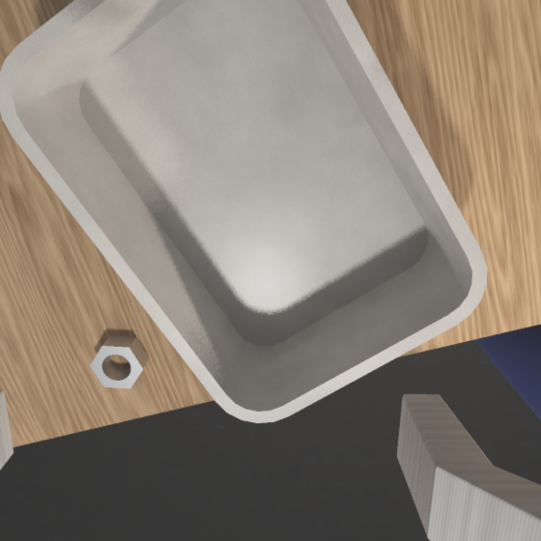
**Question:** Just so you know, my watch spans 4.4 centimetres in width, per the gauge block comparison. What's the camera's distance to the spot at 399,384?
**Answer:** around 116.8 centimetres

